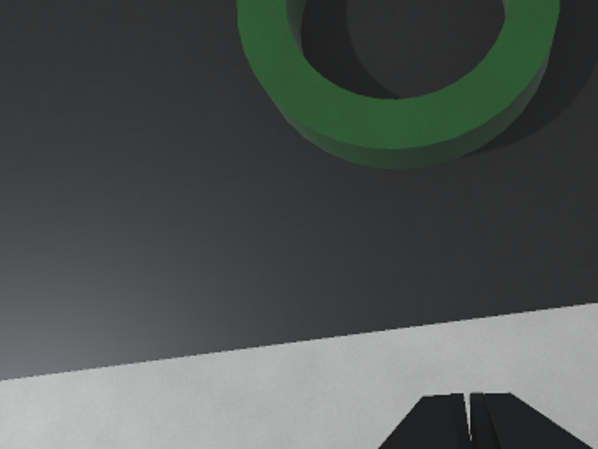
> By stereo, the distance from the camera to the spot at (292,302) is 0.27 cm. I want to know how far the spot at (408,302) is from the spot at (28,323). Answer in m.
~0.132 m
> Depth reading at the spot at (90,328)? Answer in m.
~0.28 m
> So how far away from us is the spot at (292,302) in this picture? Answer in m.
Roughly 0.267 m. The 0.27 cm figure must have the wrong number or unit.
